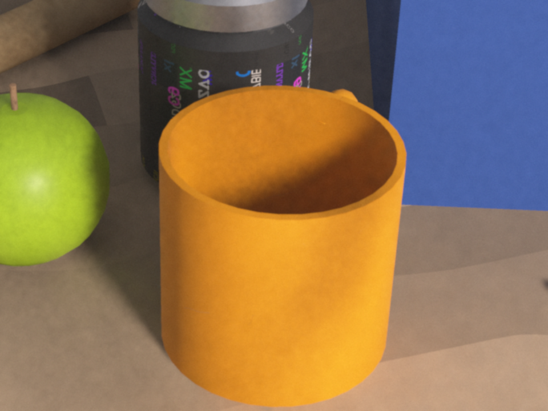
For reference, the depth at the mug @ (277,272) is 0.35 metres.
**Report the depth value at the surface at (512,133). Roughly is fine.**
0.44 metres

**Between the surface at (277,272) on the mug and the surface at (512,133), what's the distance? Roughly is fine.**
0.13 metres

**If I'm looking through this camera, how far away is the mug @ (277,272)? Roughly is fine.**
0.35 metres

